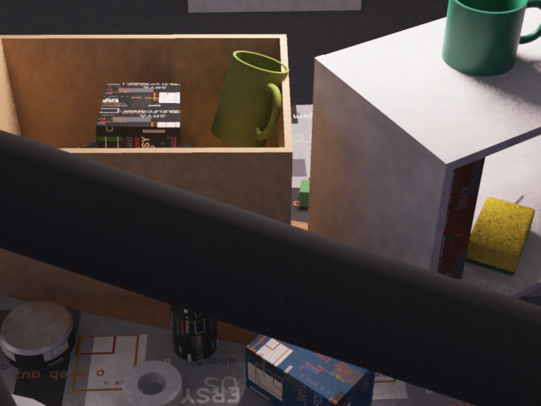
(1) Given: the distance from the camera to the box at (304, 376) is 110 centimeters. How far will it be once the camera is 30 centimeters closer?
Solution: That comes to 80 centimeters.
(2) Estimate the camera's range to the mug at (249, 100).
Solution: 127.5 centimeters from the camera.
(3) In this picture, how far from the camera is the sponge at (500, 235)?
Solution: The depth is 133.4 centimeters.
